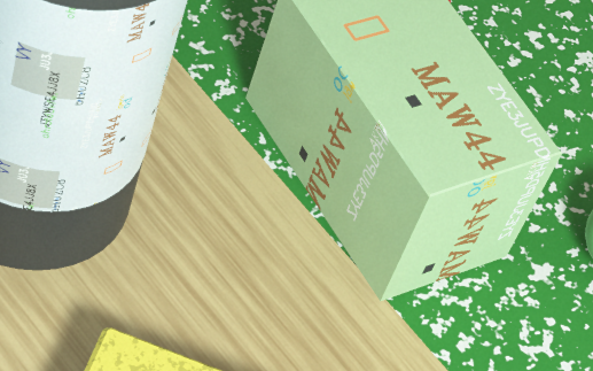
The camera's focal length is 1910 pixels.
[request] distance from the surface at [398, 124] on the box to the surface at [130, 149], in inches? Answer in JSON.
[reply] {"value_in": 4.4}
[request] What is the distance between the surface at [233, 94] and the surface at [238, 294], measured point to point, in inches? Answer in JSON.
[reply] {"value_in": 4.4}
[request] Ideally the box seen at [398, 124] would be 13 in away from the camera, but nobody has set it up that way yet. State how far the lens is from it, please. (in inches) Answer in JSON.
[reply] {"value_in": 30.8}
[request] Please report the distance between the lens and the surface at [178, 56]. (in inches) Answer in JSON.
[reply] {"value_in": 34.6}
